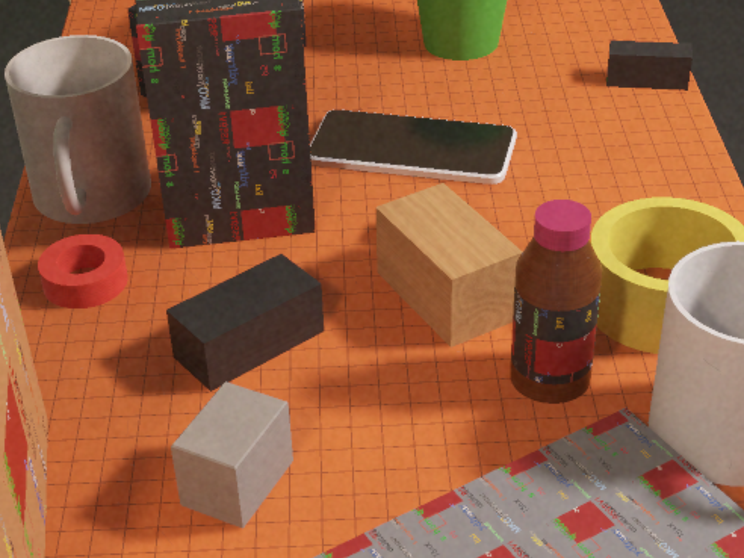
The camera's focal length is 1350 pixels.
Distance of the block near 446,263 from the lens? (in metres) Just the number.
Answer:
0.802
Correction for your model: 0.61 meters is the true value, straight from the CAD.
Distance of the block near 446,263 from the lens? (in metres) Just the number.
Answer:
0.61
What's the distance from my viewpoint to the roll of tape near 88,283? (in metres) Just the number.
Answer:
0.655
